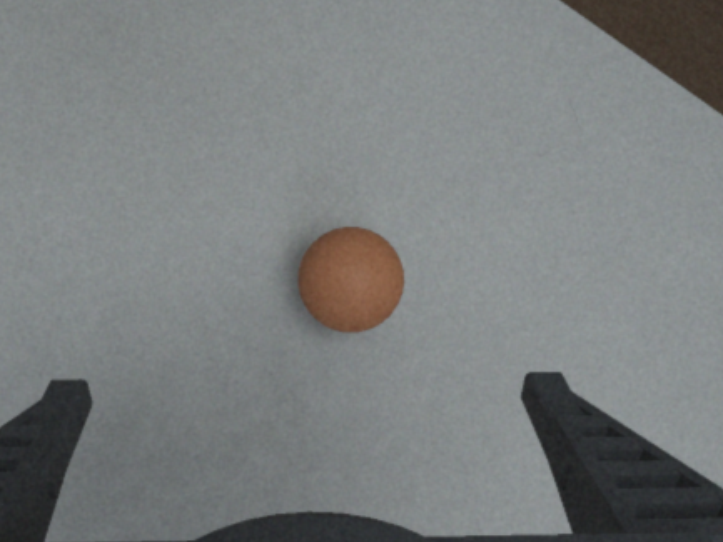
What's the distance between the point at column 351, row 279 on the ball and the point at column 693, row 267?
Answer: My estimate is 0.185 m.
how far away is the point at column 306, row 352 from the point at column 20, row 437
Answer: Somewhere around 0.137 m.
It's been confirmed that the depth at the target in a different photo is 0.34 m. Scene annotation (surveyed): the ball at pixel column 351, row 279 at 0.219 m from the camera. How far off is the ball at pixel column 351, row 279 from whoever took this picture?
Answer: 0.219 m.
